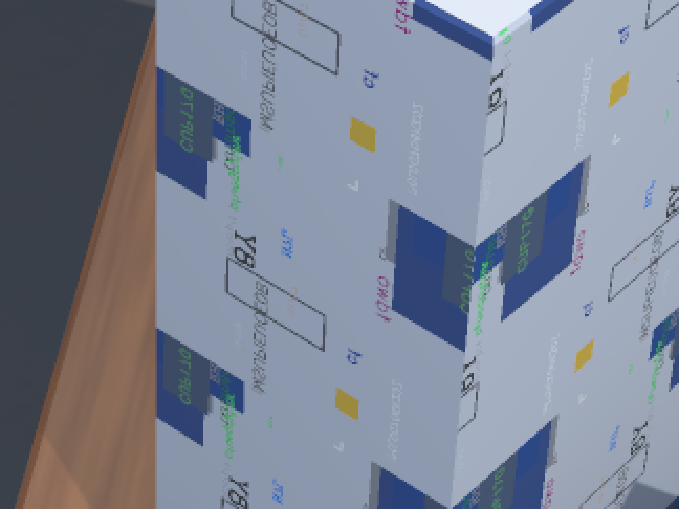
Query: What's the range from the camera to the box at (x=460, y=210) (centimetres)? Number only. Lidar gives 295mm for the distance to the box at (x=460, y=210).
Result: 29.5
